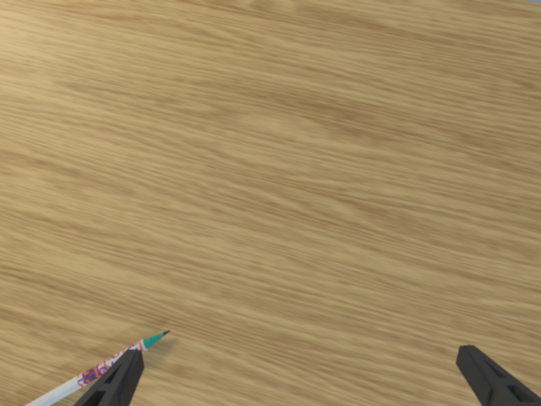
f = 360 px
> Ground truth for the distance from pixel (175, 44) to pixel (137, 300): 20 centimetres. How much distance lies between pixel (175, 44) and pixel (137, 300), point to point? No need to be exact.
20 centimetres
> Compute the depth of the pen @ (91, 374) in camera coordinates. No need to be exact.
23 centimetres
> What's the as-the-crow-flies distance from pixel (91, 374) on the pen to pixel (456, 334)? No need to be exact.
23 centimetres
